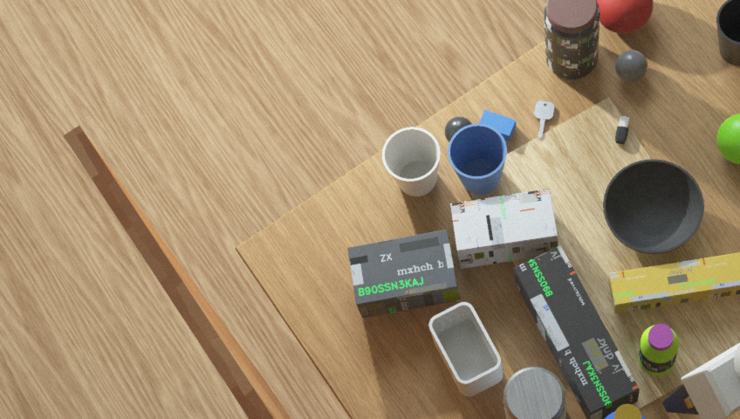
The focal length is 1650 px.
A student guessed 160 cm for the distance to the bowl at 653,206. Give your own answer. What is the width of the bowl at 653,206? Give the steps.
Distance from the camera: about 210.0 cm
Edge pixels: (618, 171), (688, 240)
Size in pixels = sqrt((688 - 618)^2 + (240 - 171)^2) = 98 px
Physical size = distance from the camera * size in pixels / focal length = 210.0 * 98 / 1650 = 12.5 cm
